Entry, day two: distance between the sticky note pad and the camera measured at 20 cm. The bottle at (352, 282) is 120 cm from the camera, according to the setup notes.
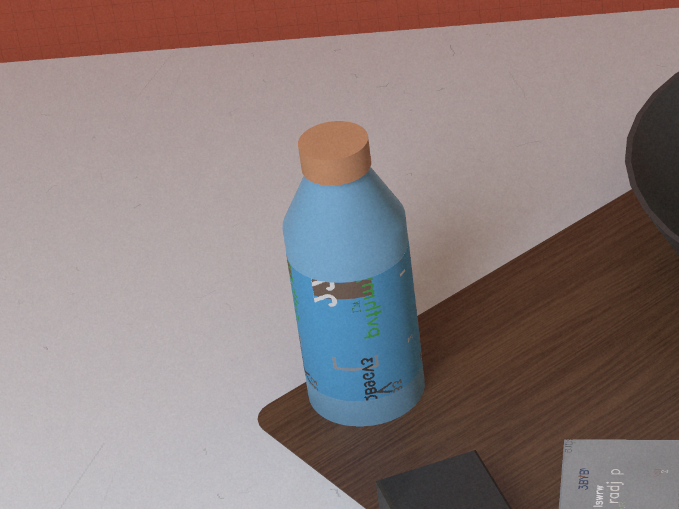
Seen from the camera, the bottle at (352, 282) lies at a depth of 120 cm.
